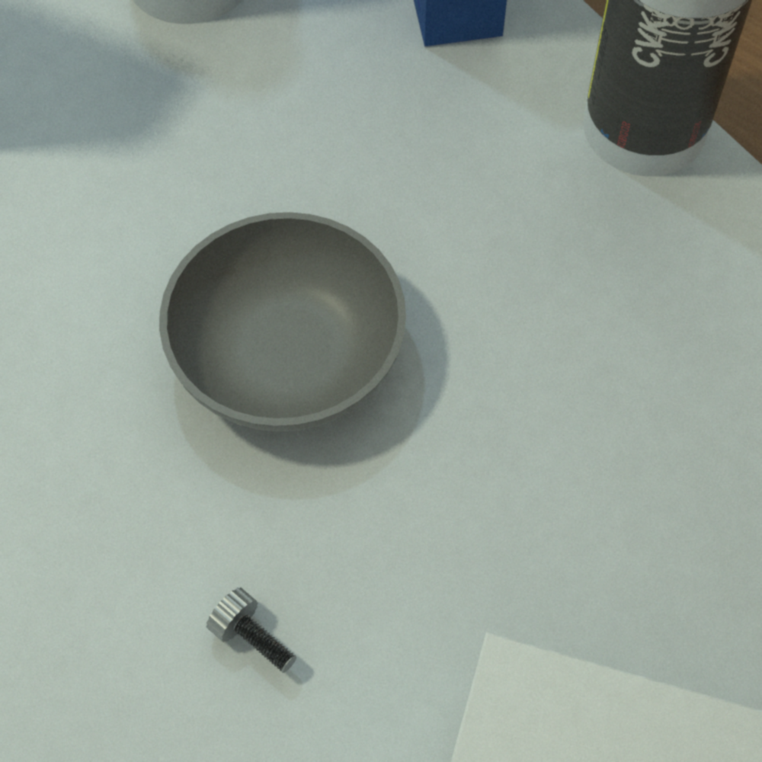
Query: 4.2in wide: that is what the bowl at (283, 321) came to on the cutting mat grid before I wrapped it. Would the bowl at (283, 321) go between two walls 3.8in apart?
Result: No.
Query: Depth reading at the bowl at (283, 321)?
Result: 25.5in.
